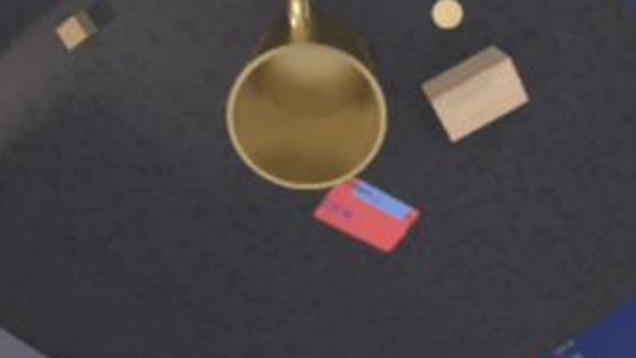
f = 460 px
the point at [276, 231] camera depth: 17 in
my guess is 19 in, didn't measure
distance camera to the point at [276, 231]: 17 in
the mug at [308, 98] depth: 14 in
